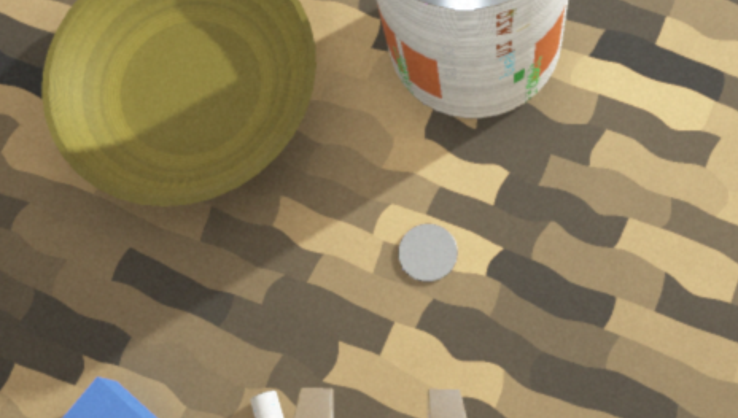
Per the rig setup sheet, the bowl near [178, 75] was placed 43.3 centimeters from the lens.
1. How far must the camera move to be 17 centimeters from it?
26.3 centimeters
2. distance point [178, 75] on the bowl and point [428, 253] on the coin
13.8 centimeters
